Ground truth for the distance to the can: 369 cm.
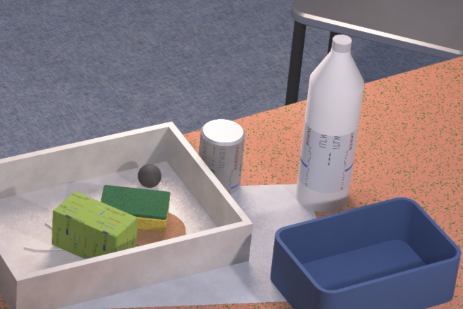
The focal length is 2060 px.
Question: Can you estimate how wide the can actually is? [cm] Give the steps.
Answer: Distance ~ 369.0 cm (as stated)
Edge pixels: (199, 154), (242, 158)
Apparent size = sqrt((242 - 199)**2 + (158 - 154)**2) = 43 px
True size = distance * apparent size / focal length = 369.0 * 43 / 2060 = 7.7 cm
